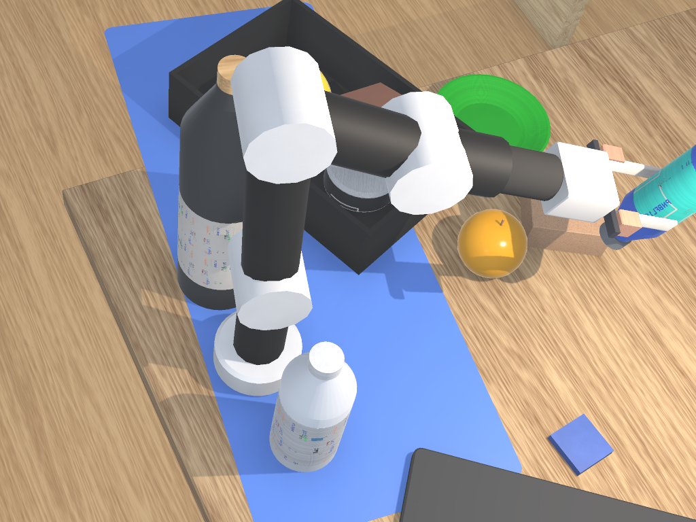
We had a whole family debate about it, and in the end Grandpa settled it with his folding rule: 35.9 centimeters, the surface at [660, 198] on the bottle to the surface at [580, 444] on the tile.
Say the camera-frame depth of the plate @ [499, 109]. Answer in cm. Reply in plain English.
The camera is 165.9 centimeters from the plate @ [499, 109].
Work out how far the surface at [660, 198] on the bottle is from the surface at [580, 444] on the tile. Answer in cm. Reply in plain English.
From what you told me, 35.9 centimeters.
